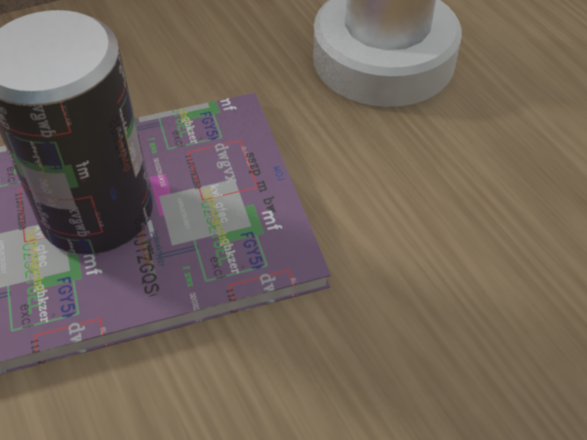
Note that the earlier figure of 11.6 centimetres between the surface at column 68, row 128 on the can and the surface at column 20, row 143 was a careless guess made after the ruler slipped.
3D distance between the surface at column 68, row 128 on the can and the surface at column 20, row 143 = 2.8 centimetres.
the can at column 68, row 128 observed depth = 34.5 centimetres.
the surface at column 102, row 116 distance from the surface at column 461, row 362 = 22 centimetres.
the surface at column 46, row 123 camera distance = 34 centimetres.
